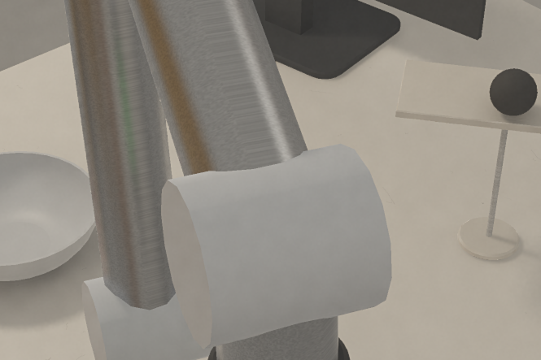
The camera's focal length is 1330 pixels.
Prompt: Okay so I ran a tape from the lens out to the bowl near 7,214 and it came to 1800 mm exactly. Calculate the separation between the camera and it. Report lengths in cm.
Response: 180

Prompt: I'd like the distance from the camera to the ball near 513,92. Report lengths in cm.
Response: 156.5

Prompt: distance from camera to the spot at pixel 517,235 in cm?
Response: 177.5

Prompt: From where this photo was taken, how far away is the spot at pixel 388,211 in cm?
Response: 182.7

